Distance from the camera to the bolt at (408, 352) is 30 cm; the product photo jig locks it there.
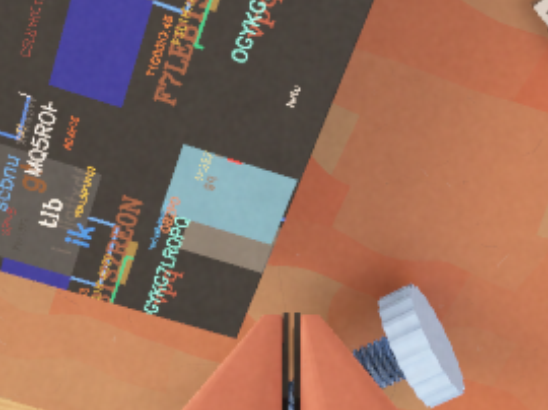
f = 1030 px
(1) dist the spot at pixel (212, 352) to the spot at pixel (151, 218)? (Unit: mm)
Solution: 90
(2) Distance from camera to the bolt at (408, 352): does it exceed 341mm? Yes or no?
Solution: No.
